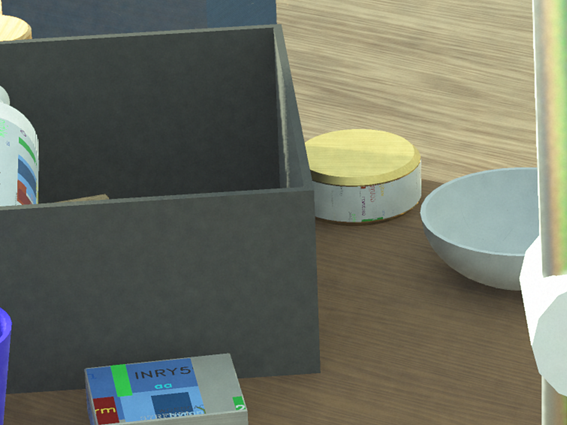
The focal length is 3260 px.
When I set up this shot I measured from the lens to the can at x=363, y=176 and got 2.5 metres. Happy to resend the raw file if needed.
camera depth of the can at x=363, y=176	2.5 metres
